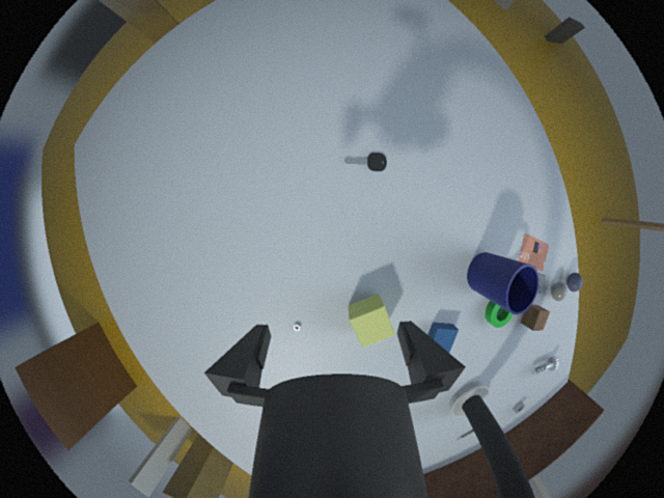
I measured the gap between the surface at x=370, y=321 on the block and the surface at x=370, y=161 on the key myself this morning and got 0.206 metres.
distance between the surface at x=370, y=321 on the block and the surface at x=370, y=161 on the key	0.206 metres
